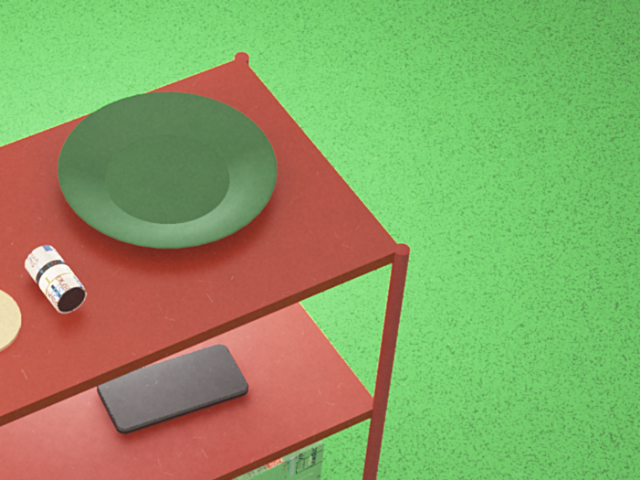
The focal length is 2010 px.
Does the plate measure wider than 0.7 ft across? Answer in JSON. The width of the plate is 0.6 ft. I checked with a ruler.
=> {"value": false}
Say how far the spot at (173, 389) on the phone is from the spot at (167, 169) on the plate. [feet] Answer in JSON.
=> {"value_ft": 0.7}
